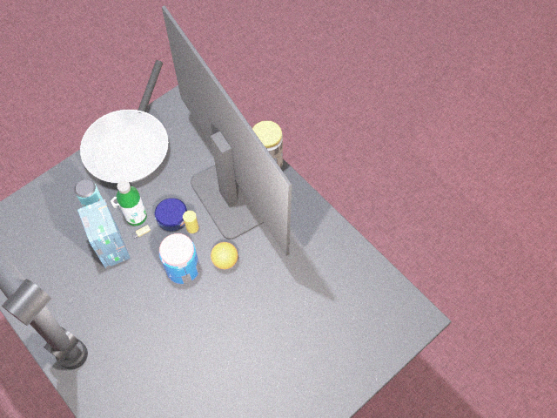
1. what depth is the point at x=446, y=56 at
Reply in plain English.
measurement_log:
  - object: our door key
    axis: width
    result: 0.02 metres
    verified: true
Roughly 3.12 metres from the viewpoint.
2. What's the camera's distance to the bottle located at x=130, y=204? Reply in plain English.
Around 1.62 metres.
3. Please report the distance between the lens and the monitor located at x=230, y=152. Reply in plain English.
The depth is 1.51 metres.
